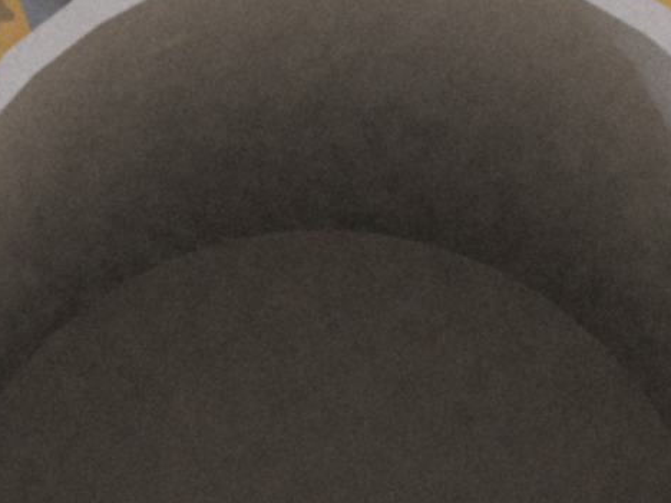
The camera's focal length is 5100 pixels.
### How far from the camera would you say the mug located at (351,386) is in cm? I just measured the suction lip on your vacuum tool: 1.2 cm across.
52.2 cm

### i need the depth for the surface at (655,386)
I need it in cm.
51.6 cm

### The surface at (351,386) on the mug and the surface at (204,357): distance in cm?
1.5 cm

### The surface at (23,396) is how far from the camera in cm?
52 cm

